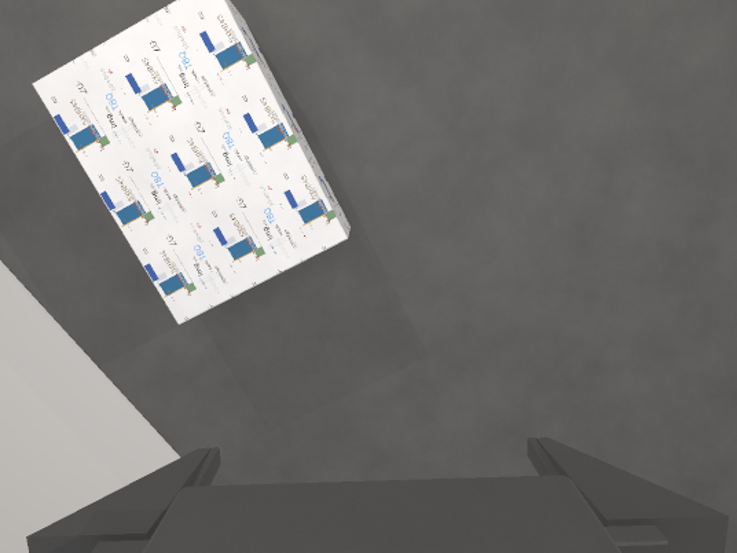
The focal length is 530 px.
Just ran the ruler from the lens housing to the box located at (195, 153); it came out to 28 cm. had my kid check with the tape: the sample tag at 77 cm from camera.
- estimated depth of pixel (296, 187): 28 cm.
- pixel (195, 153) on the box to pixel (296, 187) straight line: 6 cm.
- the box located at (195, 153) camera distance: 28 cm.
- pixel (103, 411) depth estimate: 109 cm.
